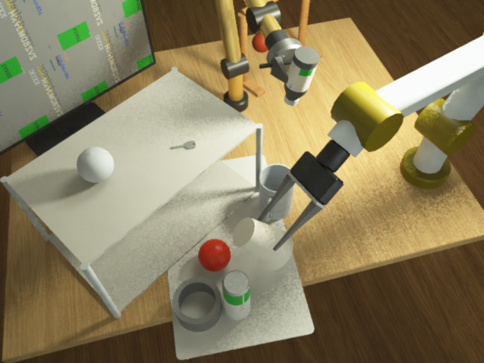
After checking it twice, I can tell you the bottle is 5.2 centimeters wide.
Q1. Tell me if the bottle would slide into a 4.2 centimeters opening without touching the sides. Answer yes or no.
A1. No

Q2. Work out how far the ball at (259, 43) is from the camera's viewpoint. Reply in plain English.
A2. Depth: 147.4 centimeters.

